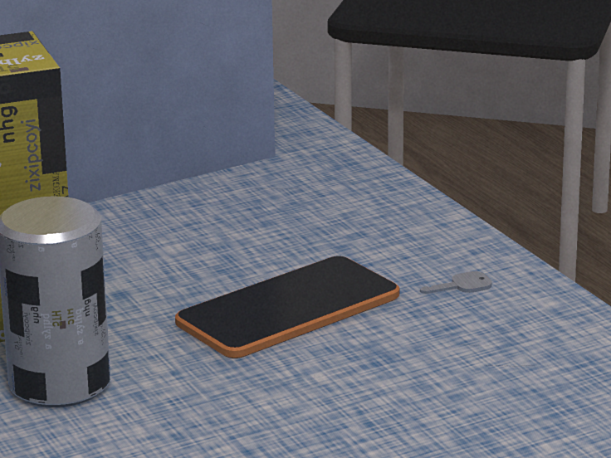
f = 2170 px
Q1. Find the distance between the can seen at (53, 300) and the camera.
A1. The depth at the can seen at (53, 300) is 4.4 feet.

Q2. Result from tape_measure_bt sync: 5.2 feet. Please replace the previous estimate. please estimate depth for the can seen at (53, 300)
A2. The can seen at (53, 300) has a depth from the camera of 5.2 feet.

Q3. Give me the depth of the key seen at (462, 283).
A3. The camera sees the key seen at (462, 283) at a depth of 5.9 feet.

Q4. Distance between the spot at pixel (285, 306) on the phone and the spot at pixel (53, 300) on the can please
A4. Measured in 3D, the distance from the spot at pixel (285, 306) on the phone to the spot at pixel (53, 300) on the can is 0.8 feet.

